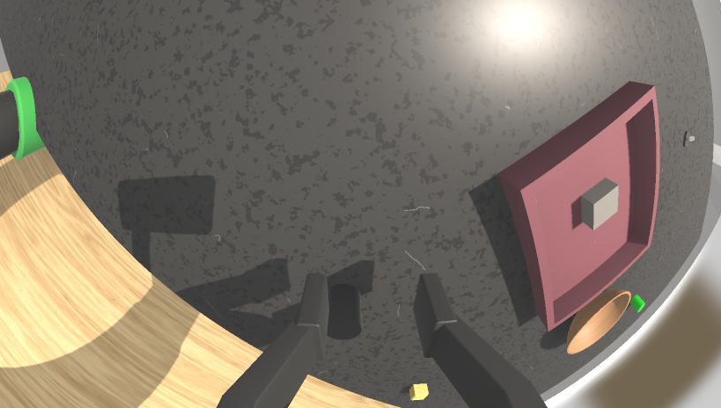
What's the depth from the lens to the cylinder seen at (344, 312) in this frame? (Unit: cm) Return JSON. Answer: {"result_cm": 14.8}
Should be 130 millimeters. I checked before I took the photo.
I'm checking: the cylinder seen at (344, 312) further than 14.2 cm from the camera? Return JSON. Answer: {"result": false}
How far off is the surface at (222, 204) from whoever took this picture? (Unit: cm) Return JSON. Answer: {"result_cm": 12.6}
